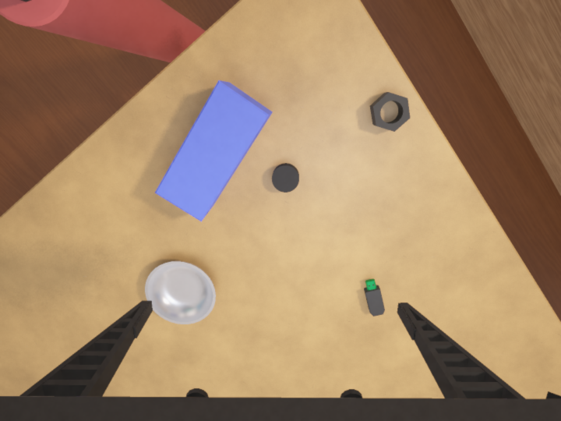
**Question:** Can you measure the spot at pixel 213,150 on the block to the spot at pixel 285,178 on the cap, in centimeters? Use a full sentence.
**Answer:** A string stretched from the spot at pixel 213,150 on the block to the spot at pixel 285,178 on the cap would measure 8.2 cm.

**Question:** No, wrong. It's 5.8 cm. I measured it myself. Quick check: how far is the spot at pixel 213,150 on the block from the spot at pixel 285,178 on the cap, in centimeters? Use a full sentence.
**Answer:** Taking depth into account, the spot at pixel 213,150 on the block and the spot at pixel 285,178 on the cap are 5.8 cm apart.

